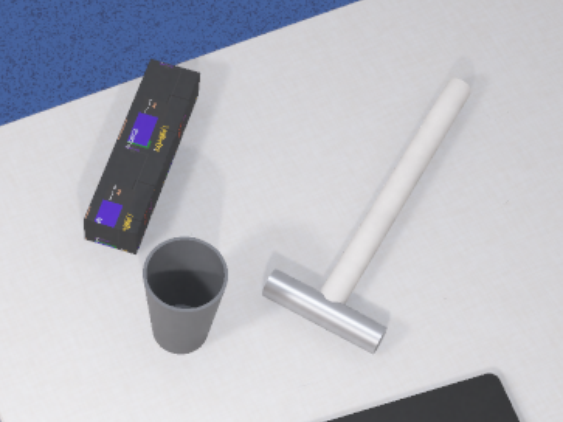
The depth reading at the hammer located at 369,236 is 138 centimetres.
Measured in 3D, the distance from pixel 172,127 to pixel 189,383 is 24 centimetres.
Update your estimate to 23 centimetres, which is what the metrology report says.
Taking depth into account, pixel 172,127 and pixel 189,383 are 23 centimetres apart.
